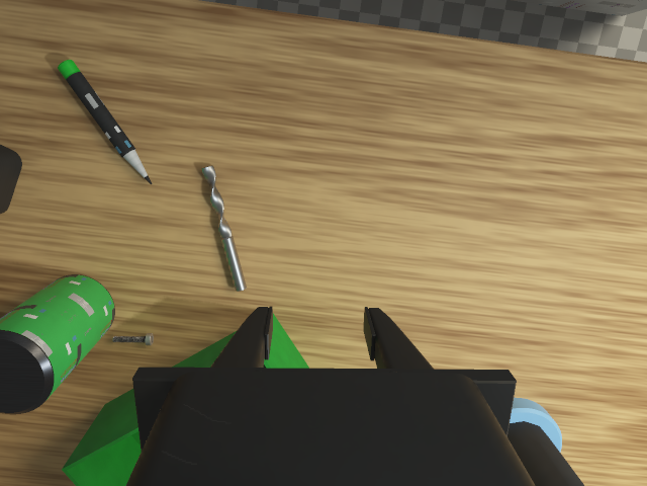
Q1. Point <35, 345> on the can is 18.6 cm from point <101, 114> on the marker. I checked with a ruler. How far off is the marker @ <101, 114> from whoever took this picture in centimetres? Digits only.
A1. 38

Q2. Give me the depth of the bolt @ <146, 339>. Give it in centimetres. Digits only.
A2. 43.8

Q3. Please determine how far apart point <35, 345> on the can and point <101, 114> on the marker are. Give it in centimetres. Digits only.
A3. 18.6

